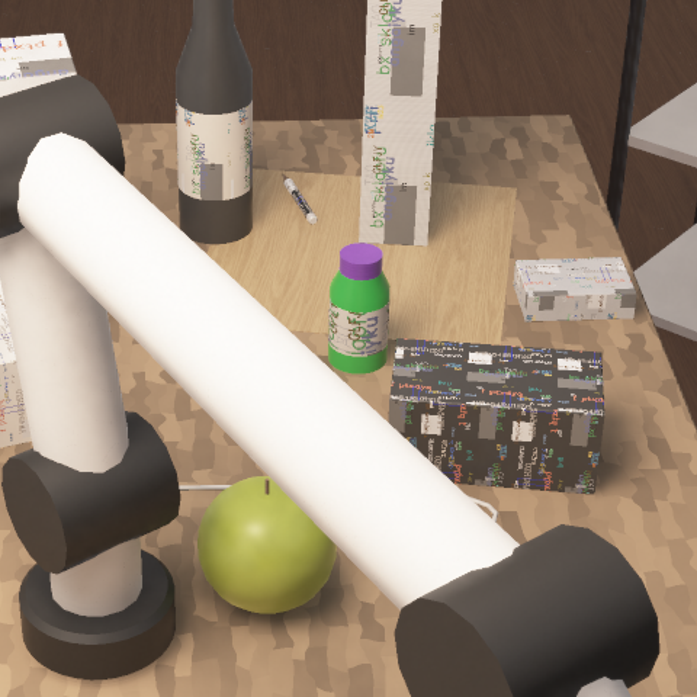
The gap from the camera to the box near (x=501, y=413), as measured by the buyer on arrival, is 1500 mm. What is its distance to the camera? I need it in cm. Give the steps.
Distance = 150.0 cm (as stated)
So the depth is 150.0 cm.
